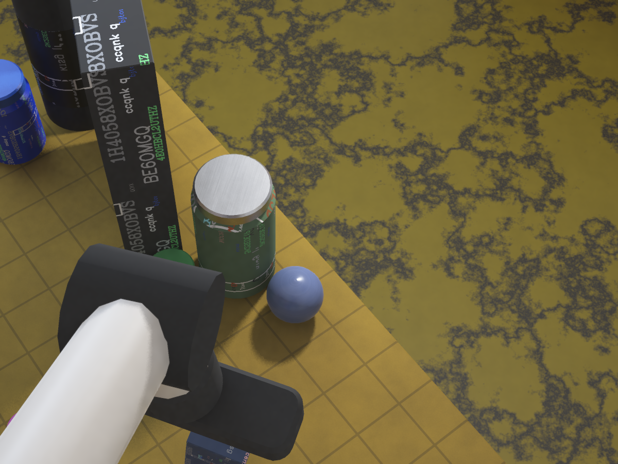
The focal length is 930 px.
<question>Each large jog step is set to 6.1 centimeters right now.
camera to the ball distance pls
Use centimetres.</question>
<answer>88 centimeters</answer>
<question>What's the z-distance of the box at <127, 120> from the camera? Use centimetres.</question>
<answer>74 centimeters</answer>
